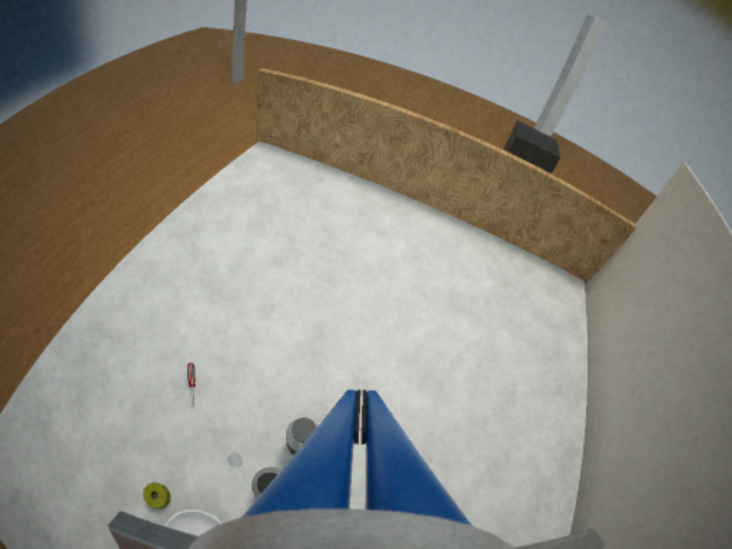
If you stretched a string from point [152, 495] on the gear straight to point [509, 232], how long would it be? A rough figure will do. The segment joining point [152, 495] on the gear and point [509, 232] has a length of 35 inches.
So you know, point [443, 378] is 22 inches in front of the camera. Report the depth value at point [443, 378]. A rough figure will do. Relative to the camera, point [443, 378] sits at a depth of 22 inches.
